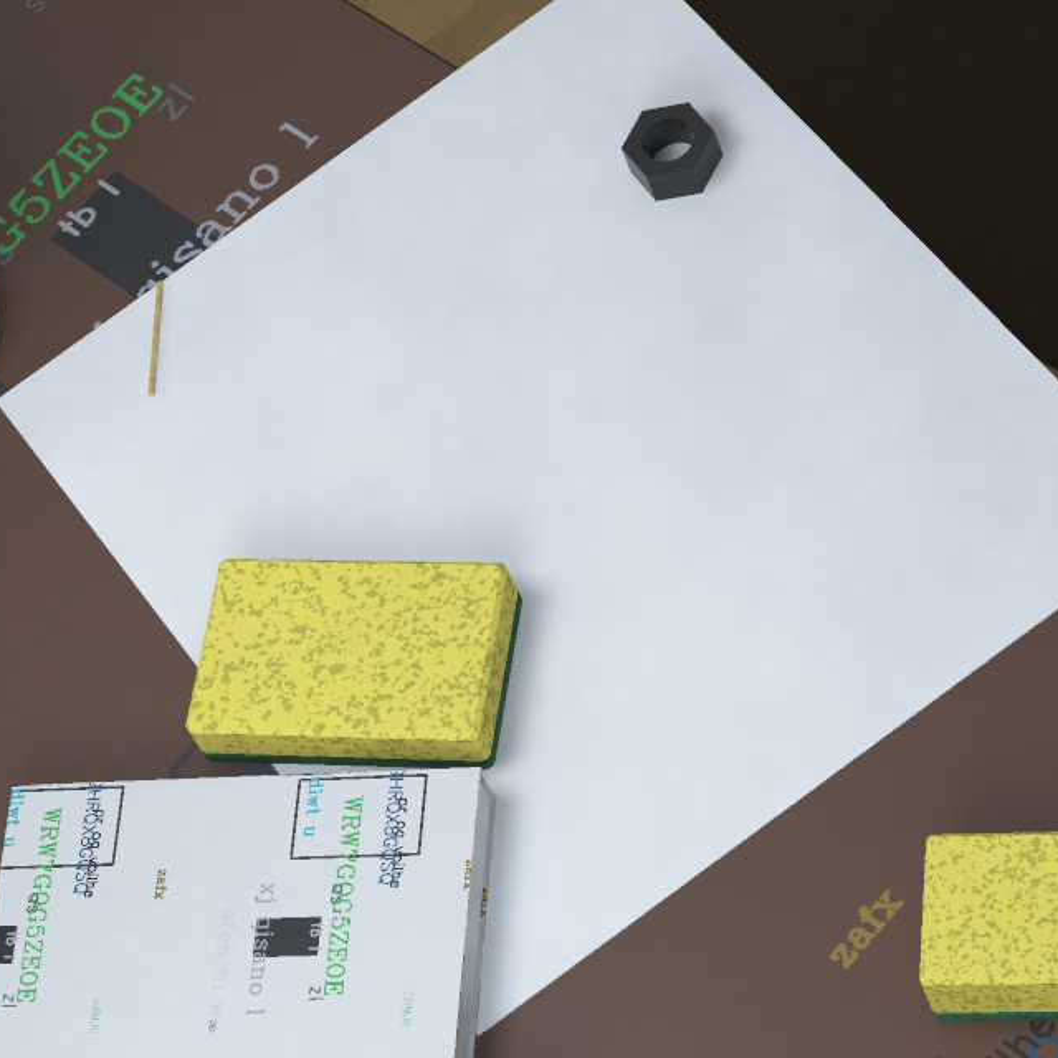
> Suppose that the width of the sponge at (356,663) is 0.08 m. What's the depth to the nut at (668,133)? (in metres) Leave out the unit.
1.75
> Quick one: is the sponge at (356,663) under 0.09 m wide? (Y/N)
Y
